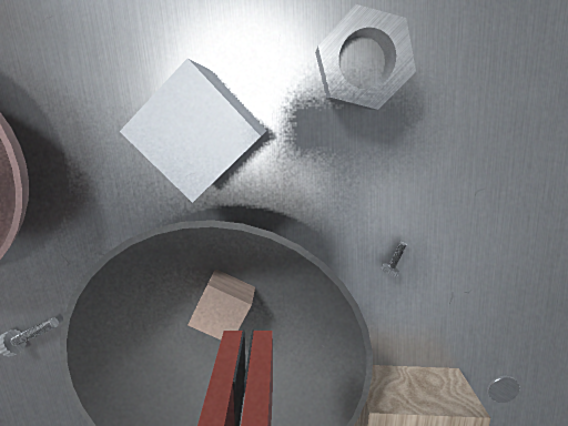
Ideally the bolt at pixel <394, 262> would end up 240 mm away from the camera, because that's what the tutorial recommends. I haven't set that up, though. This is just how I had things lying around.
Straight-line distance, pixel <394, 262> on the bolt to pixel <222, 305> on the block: 95 mm.
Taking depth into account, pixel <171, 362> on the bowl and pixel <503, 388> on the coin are 202 mm apart.
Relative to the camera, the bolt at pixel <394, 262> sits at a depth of 202 mm.
